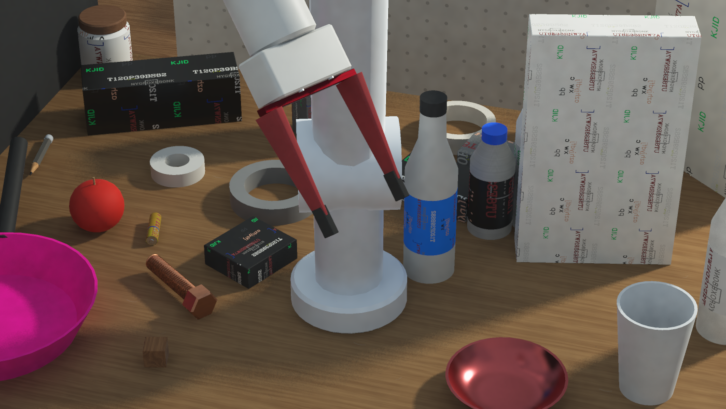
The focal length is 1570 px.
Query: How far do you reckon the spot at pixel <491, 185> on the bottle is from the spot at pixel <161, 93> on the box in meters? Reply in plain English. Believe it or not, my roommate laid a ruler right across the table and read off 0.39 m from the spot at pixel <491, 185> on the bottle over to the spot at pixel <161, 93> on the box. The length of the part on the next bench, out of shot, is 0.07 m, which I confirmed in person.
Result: Based on your figure, 0.39 m.
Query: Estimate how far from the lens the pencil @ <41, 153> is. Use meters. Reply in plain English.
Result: That's 1.61 m.
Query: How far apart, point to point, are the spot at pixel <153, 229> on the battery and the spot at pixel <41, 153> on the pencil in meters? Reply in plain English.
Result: Straight line: 0.19 m.
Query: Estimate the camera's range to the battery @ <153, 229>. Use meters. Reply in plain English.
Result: It's 1.49 m away.
